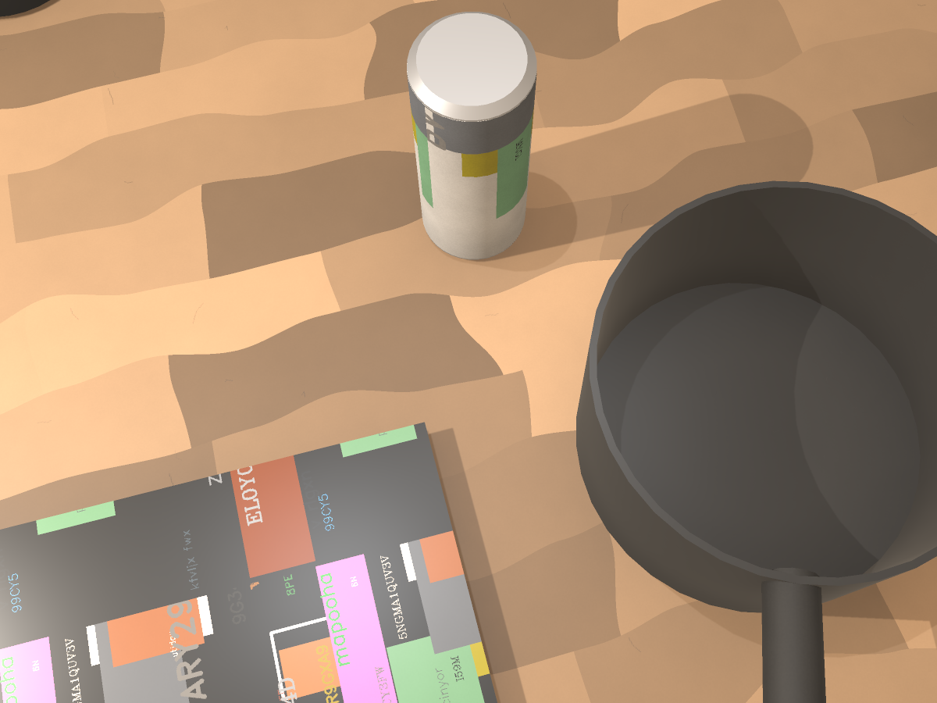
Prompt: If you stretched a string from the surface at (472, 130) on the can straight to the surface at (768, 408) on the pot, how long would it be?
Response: Around 200mm.

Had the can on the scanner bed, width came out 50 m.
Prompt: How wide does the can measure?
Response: About 50mm, going by the photo. Is 50 m a typo?

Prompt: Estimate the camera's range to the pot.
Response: Around 516mm.

